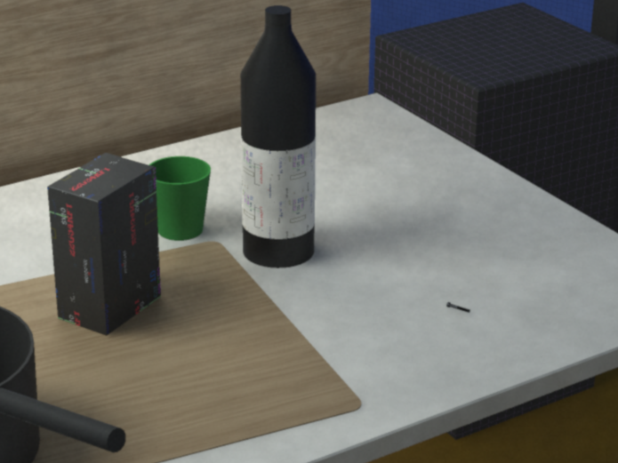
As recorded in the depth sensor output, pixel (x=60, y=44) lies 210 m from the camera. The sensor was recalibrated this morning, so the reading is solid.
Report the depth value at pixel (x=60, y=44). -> It looks closer to 209 centimeters, so I'd double-check that 210 m.
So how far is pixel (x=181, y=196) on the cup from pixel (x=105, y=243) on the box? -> approximately 23 centimeters
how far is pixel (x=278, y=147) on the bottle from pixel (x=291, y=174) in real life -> approximately 4 centimeters
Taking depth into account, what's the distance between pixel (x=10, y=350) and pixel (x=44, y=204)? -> approximately 47 centimeters
